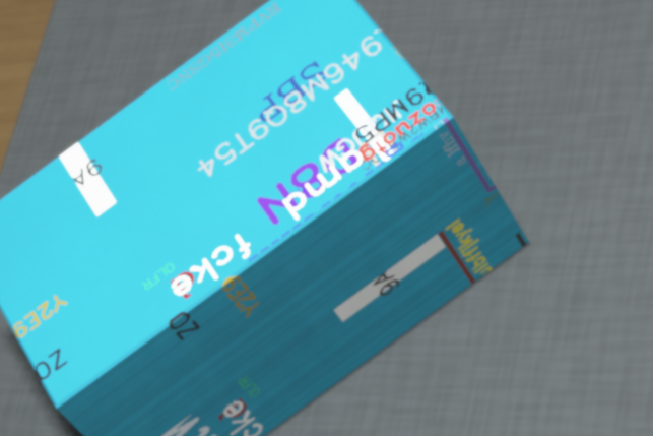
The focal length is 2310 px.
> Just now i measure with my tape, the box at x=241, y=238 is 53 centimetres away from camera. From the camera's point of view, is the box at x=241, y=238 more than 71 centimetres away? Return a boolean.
false
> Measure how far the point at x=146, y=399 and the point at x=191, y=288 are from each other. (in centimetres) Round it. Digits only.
3
